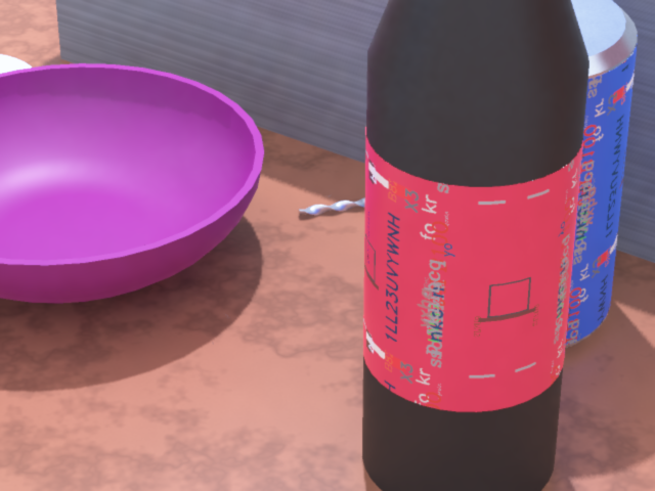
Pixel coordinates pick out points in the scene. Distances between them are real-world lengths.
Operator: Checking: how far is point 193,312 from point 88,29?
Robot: 191mm
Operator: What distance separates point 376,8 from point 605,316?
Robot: 148mm
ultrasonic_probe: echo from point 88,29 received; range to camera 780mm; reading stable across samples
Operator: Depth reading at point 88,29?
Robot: 780mm
